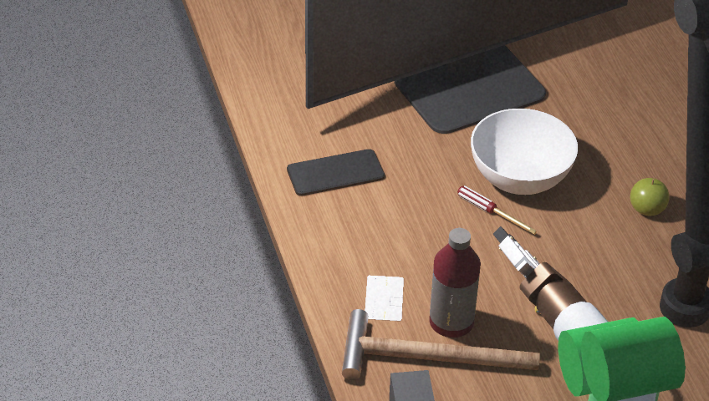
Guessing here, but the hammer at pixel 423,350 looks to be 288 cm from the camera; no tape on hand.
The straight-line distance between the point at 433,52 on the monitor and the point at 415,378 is 64 cm.
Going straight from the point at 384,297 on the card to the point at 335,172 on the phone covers 27 cm.
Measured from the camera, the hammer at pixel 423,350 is 220 cm away.
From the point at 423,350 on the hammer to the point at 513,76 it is 64 cm.
